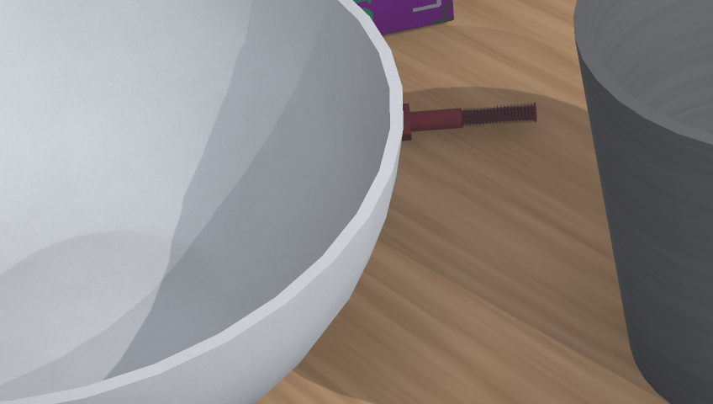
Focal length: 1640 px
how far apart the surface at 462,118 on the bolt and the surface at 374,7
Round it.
5 cm
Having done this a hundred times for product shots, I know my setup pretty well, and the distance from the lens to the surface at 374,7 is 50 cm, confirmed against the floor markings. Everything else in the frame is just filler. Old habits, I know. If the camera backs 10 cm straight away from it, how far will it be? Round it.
60 cm
